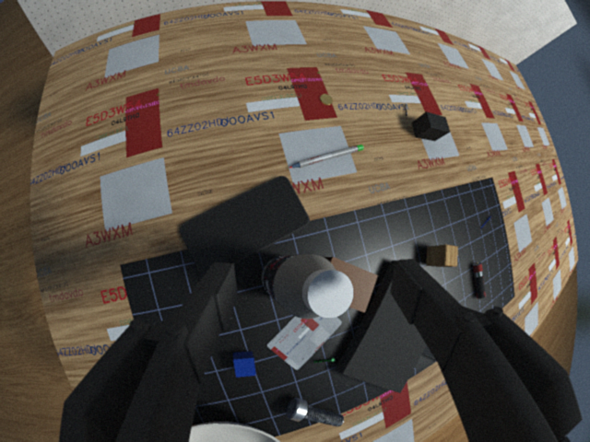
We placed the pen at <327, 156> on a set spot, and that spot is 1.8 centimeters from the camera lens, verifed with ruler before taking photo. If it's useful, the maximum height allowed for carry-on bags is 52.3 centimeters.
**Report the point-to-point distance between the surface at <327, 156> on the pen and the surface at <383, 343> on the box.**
26.1 centimeters

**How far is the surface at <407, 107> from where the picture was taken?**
39.3 centimeters

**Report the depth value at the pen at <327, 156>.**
It looks closer to 32.6 centimeters, so I'd double-check that 1.8 centimeters.

